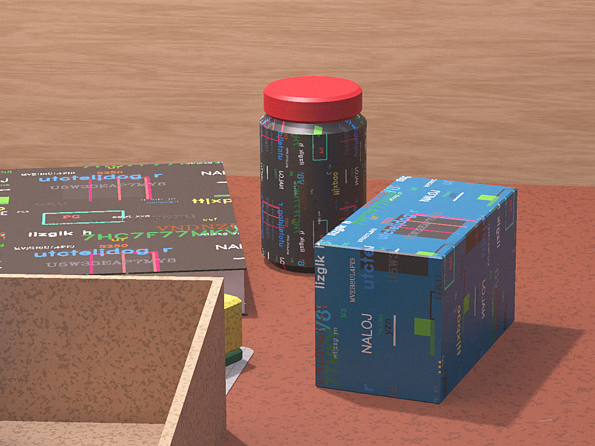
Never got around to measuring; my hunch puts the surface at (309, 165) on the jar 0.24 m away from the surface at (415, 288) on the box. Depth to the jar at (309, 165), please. 1.221 m
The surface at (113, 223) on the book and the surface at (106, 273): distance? 0.089 m
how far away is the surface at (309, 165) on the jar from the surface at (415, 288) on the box 0.196 m
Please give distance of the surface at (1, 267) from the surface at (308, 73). 0.424 m
